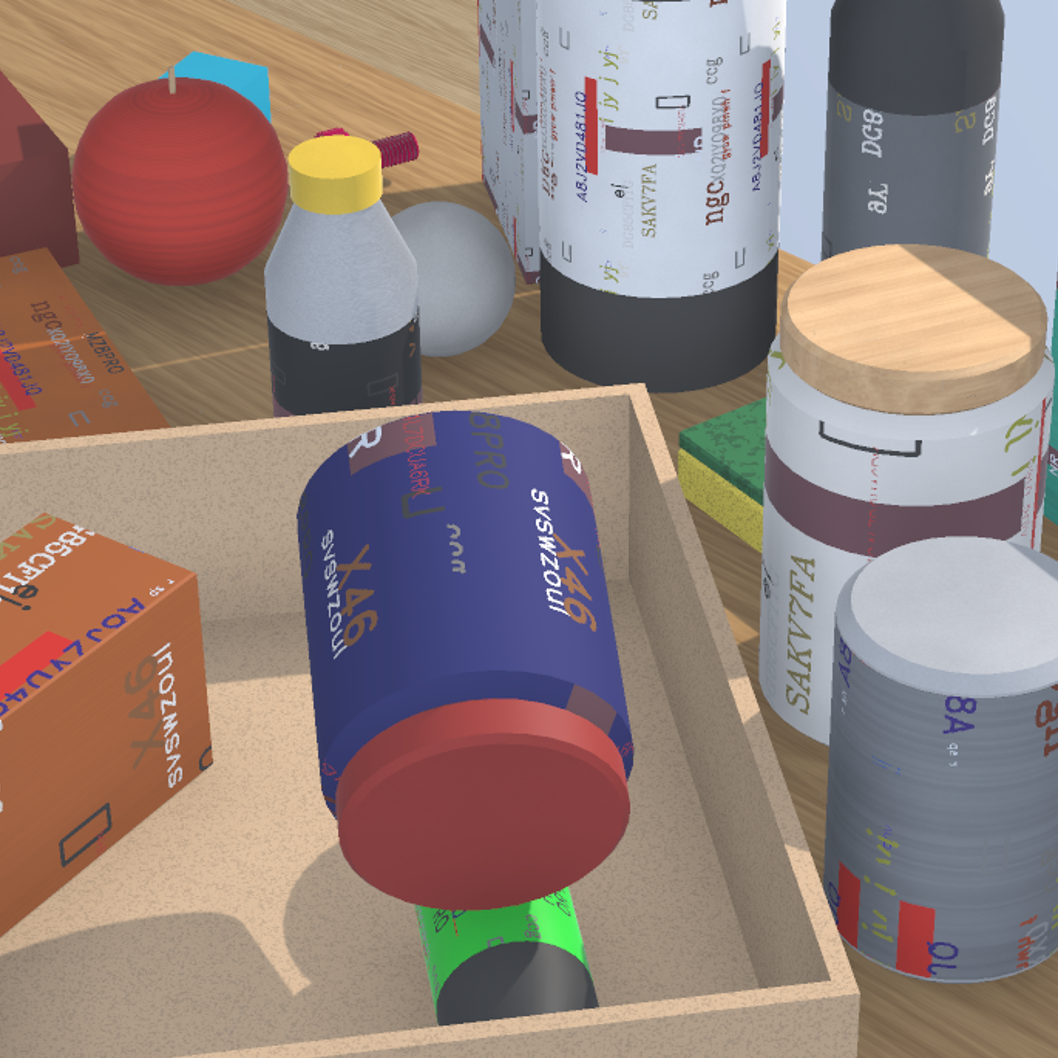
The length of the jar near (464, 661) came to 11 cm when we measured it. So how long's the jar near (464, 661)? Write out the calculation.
True span = 11.0 cm (given)
Answer: 11.0 cm
